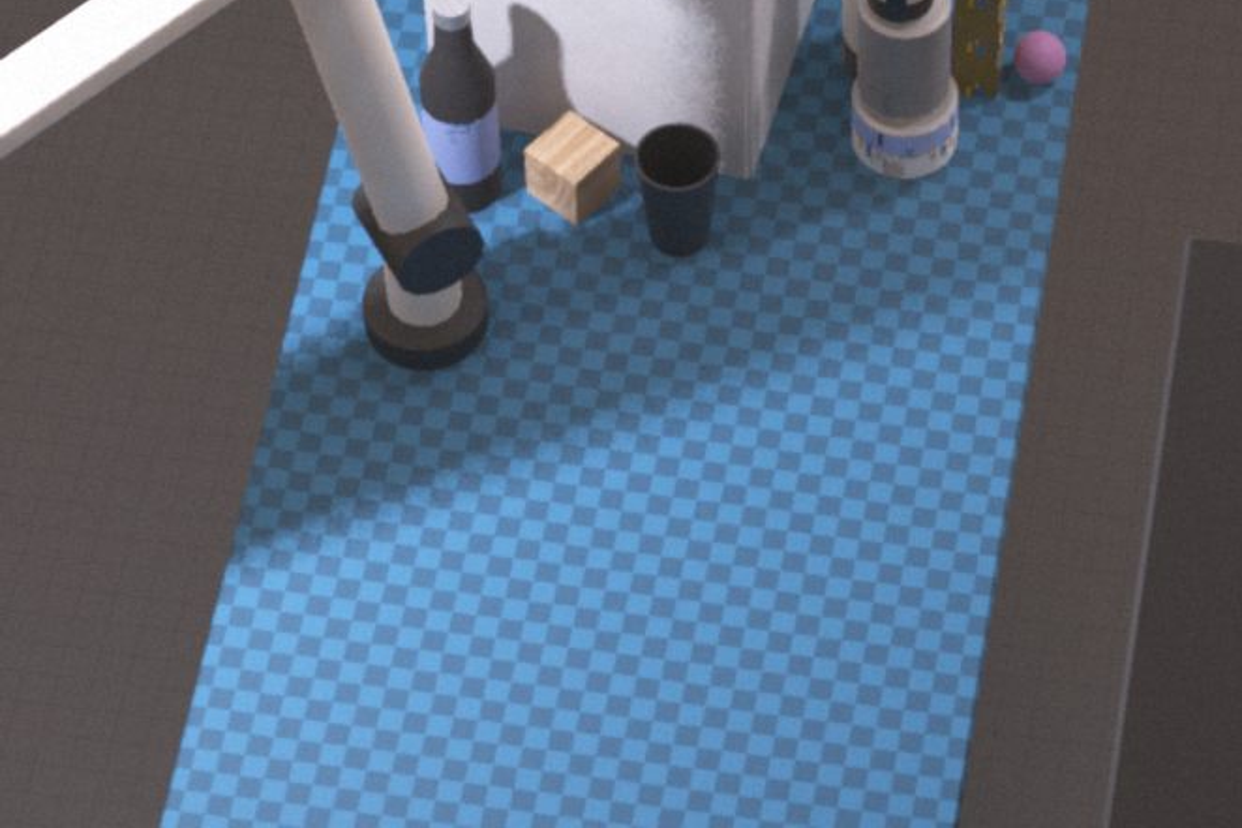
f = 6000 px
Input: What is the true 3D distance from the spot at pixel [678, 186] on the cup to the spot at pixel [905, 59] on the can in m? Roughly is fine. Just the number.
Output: 0.2
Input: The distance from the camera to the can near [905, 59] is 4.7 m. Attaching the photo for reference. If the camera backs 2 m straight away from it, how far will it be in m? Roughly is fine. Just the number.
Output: 6.7
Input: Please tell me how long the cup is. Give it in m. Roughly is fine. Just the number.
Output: 0.1
